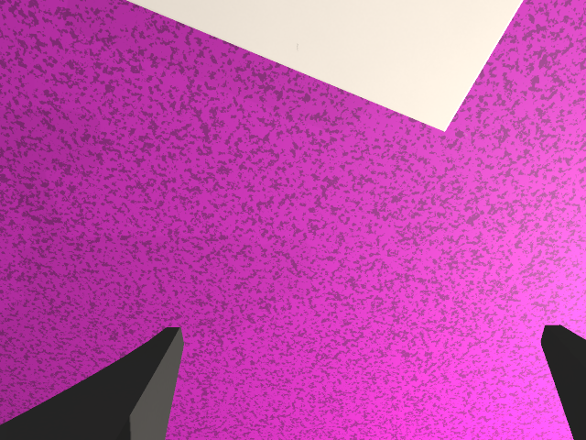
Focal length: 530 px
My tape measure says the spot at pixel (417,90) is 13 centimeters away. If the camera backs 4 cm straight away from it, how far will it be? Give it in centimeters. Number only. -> 17
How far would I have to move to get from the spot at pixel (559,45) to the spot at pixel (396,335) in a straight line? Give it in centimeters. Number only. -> 14.3
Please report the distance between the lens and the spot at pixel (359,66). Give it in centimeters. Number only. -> 12.7
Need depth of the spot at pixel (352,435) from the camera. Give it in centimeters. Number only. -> 29.5
